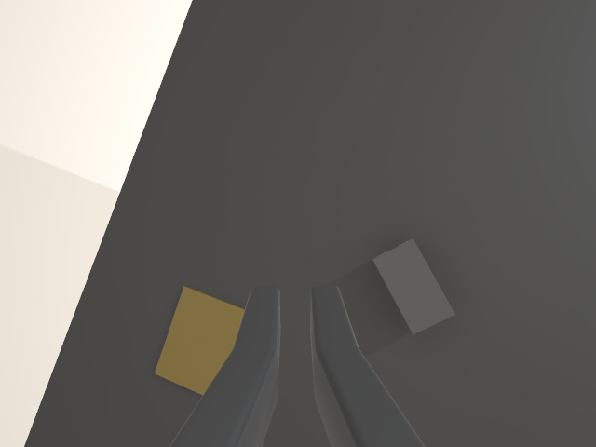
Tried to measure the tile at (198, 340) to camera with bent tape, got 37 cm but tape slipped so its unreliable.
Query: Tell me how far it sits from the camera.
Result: About 43.5 cm.
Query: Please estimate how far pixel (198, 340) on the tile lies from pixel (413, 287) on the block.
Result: About 22.8 cm.
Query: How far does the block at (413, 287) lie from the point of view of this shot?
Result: About 37.1 cm.
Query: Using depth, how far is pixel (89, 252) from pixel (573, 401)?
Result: About 140.1 cm.
